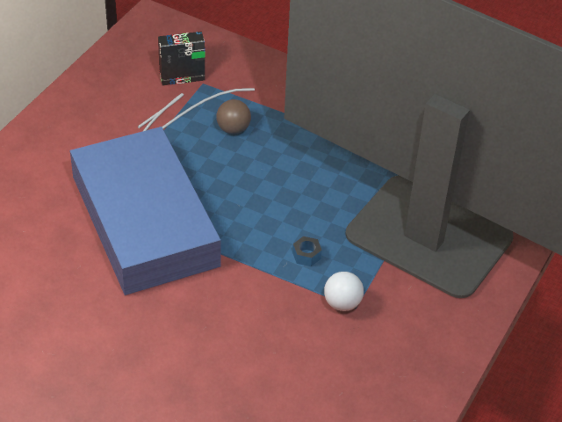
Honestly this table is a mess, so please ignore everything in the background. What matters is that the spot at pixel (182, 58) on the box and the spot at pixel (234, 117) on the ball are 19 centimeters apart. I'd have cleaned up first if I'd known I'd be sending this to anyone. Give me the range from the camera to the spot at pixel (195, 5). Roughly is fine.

447 centimeters.

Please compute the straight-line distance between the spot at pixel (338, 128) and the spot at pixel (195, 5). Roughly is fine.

238 centimeters.

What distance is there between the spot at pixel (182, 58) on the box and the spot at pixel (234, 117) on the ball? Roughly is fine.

19 centimeters.

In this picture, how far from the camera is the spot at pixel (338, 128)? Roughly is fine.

221 centimeters.

